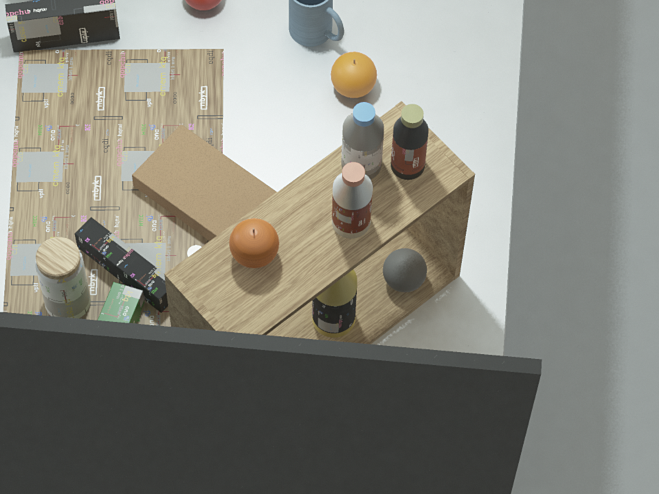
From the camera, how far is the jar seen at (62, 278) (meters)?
2.98 metres
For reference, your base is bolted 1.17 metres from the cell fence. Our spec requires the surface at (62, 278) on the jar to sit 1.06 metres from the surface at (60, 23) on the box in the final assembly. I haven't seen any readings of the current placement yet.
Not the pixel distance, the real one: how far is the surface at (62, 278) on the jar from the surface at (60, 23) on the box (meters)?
0.5 metres
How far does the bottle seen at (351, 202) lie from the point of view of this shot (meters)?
2.74 metres
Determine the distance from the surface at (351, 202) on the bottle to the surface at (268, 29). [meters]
0.7 metres
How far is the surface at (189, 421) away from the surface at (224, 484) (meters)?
0.22 metres
